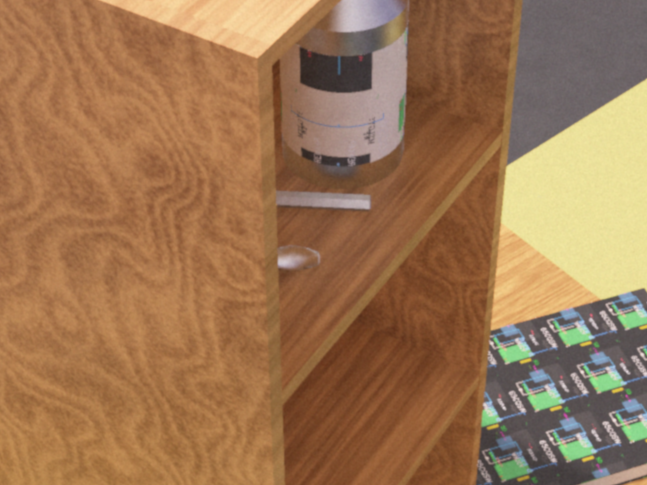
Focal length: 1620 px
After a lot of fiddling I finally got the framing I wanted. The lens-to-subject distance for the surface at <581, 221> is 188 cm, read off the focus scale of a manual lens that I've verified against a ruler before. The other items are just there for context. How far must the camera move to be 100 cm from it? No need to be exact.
88 cm
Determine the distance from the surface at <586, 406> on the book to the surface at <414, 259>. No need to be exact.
42 cm
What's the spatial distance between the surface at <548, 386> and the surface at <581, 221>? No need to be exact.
29 cm
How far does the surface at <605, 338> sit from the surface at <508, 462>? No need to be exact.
20 cm
